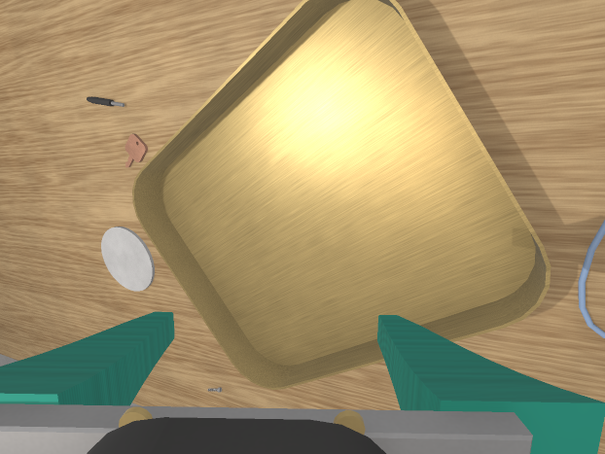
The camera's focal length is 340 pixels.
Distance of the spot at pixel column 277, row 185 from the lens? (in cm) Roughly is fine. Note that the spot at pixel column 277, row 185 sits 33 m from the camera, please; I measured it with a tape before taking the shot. About 33cm, going by the photo. Is 33 m a typo?
